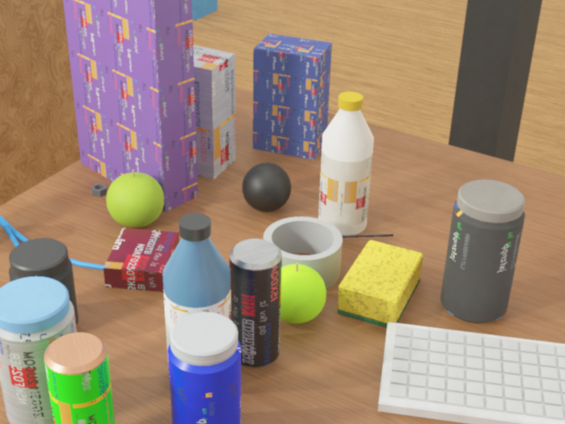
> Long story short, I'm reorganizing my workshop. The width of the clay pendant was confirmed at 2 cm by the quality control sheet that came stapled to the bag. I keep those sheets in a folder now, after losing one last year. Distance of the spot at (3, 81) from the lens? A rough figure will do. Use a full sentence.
The camera is separated from the spot at (3, 81) by 146 cm.
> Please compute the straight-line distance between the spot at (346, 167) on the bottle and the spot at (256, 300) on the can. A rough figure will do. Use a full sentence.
Between the spot at (346, 167) on the bottle and the spot at (256, 300) on the can, the distance is 28 cm.
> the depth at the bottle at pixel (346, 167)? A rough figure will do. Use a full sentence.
Measured from the camera, the bottle at pixel (346, 167) is 111 cm away.
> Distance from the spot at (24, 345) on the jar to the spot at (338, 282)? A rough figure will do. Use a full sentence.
Between the spot at (24, 345) on the jar and the spot at (338, 282), the distance is 41 cm.
